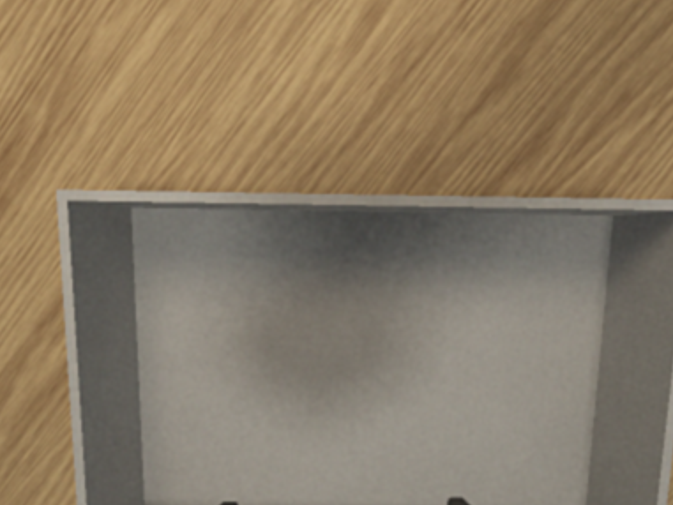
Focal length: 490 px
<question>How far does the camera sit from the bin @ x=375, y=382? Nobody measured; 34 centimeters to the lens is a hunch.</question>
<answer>27.7 centimeters.</answer>
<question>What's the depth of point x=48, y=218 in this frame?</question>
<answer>28.2 centimeters.</answer>
